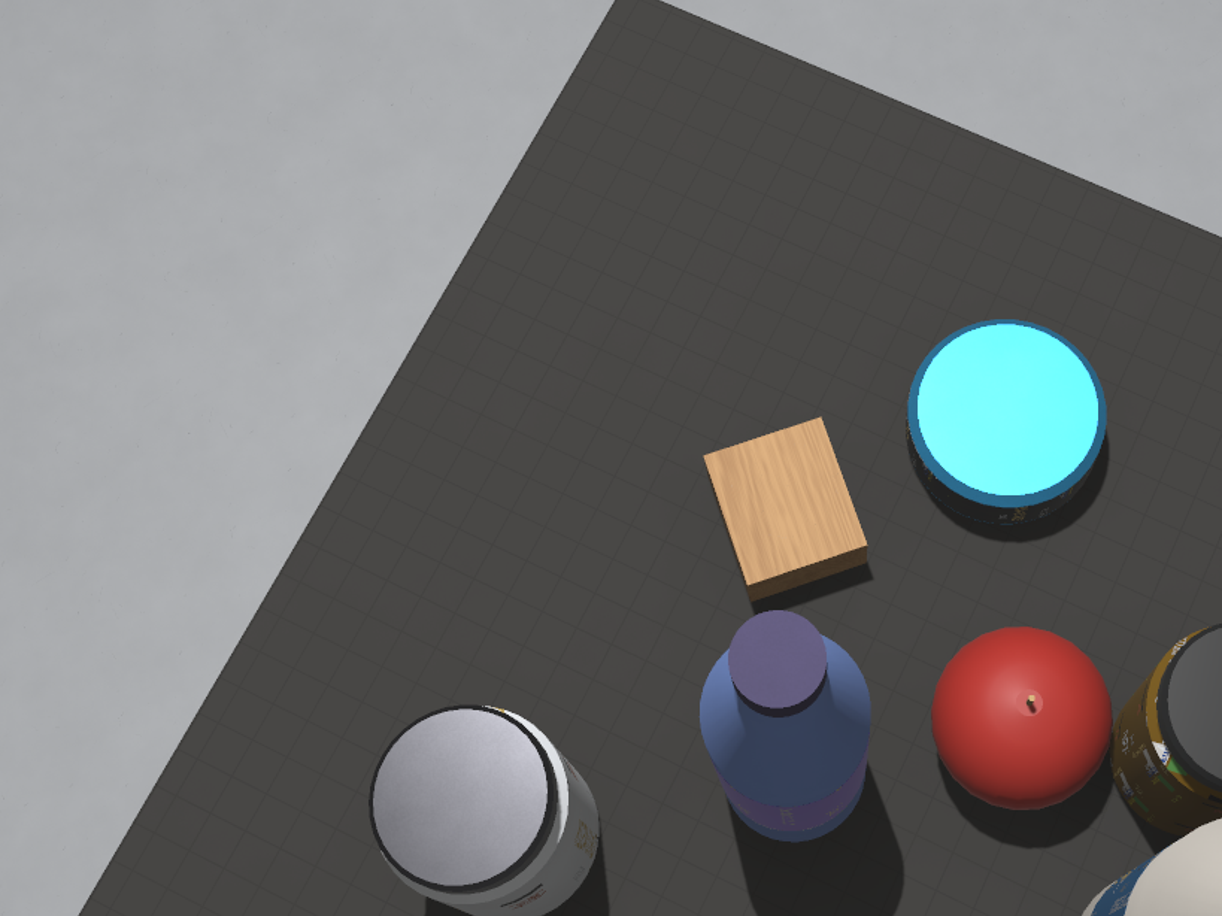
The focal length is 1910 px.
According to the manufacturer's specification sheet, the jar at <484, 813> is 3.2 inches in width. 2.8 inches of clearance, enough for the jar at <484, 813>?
No
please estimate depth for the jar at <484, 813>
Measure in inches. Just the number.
31.8
